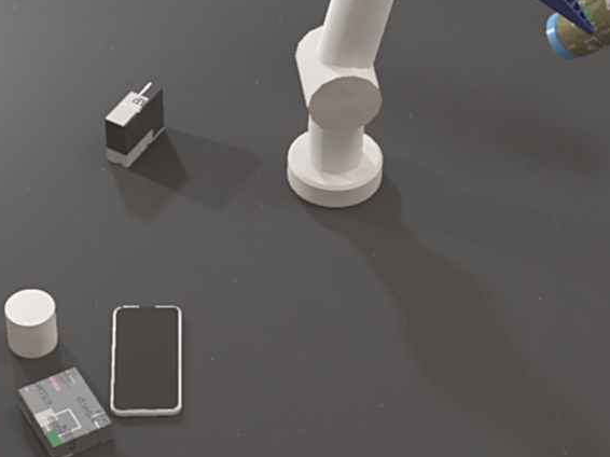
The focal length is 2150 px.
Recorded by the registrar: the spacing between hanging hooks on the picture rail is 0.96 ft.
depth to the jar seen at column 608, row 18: 7.9 ft.
